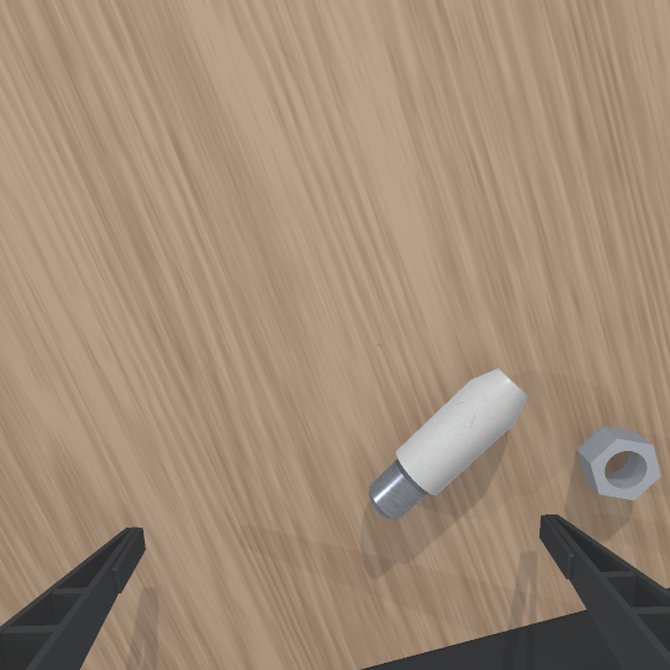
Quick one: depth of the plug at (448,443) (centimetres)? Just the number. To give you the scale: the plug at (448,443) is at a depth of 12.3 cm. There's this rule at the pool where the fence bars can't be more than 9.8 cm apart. 12.3
